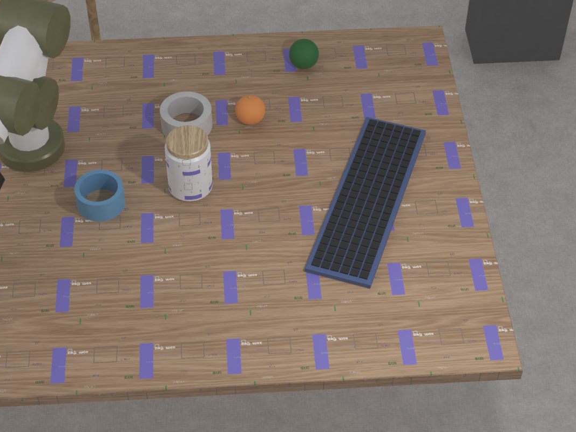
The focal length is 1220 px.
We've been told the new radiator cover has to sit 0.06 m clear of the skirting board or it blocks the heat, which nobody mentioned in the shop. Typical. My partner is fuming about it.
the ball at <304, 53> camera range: 2.67 m
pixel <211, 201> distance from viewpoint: 2.46 m
